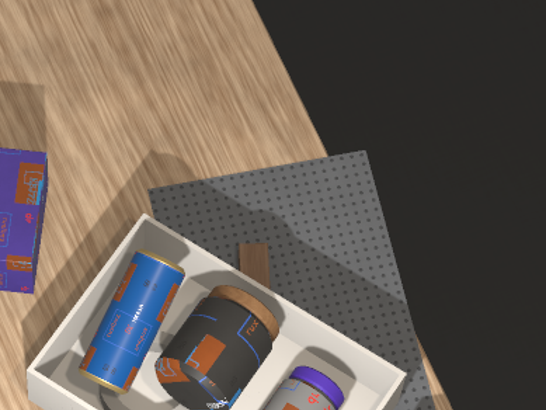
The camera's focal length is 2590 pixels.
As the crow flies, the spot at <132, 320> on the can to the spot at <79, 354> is 0.11 meters.
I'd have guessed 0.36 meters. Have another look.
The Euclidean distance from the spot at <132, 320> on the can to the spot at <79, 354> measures 0.11 meters.
